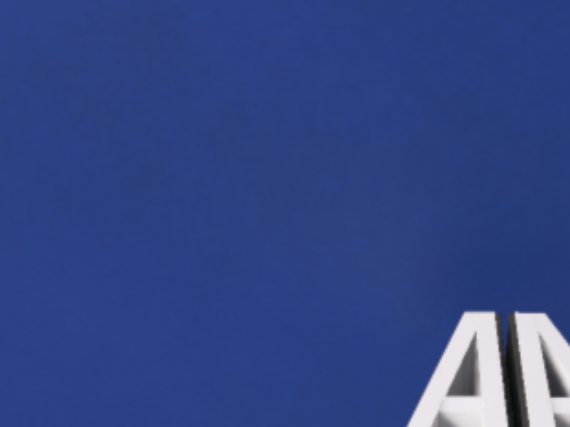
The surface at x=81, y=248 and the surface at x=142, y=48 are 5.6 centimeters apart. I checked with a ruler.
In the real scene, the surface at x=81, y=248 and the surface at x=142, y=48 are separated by 5.6 centimeters, point to point.
